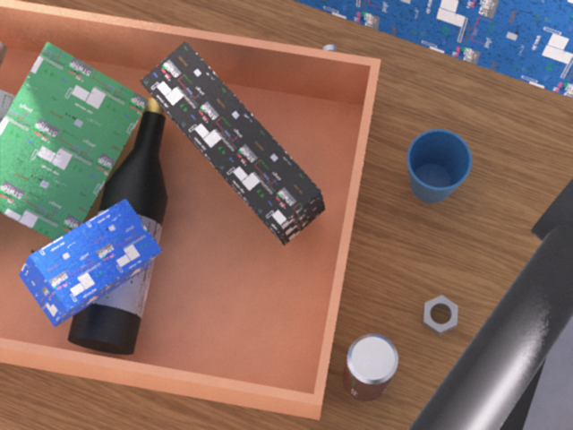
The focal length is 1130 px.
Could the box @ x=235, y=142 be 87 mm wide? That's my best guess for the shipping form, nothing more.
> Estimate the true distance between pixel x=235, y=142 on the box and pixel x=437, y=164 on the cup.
305 mm
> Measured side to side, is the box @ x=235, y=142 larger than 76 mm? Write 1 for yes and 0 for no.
0
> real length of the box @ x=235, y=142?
248 mm
